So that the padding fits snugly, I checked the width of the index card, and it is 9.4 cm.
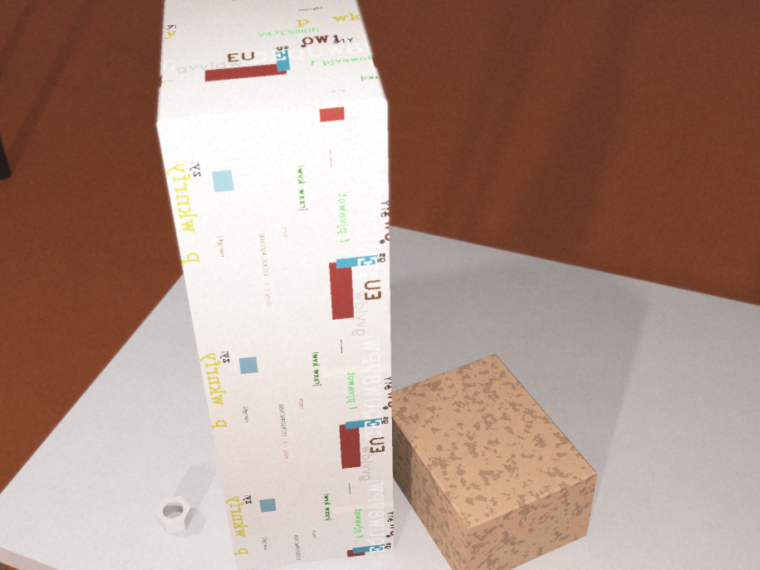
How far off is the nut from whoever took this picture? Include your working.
Physical size ≈ 1.4 cm
Edges: (156, 518), (191, 511)
Size in the image = sqrt((191 - 156)^2 + (518 - 511)^2) = 36 px
Focal length ≈ 1010 px
Distance = focal length * physical size / size in the image = 1010 * 1.4 / 36 = 39.3 cm
